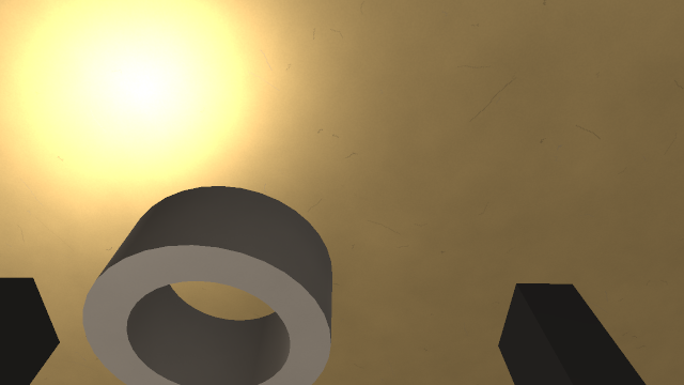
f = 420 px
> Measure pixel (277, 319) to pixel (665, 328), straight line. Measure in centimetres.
24.2 cm
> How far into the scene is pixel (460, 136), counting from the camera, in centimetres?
20 cm
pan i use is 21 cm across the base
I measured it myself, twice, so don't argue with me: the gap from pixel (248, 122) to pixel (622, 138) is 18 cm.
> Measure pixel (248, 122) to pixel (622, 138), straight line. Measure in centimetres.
18 cm
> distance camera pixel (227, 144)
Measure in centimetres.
20.6 cm
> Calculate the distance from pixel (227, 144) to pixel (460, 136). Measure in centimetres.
11.3 cm
